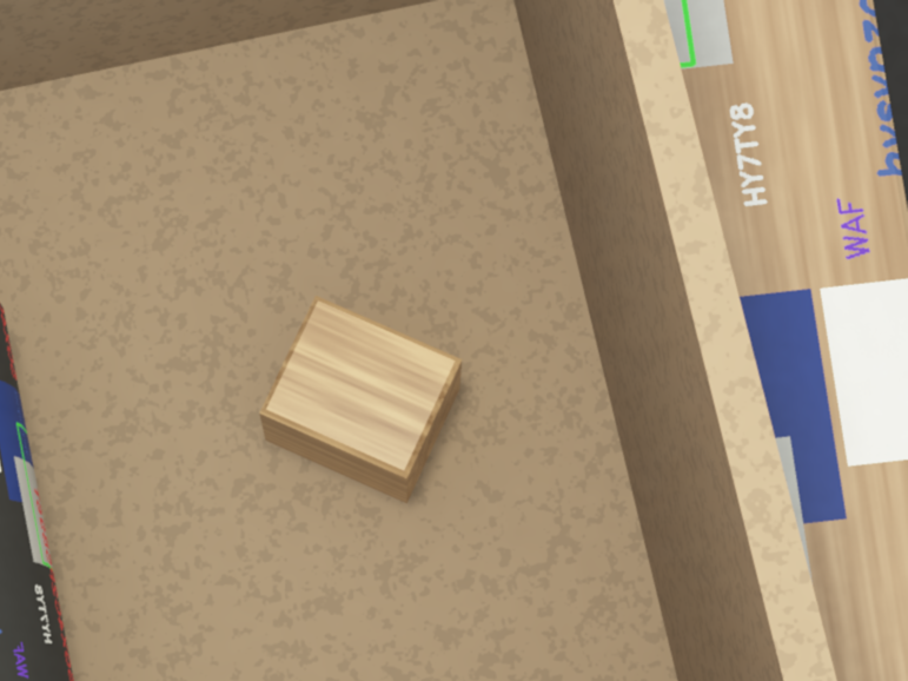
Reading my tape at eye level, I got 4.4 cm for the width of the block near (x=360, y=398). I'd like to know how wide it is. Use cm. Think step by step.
True span ~ 4.4 cm, as given
Answer: 4.4 cm
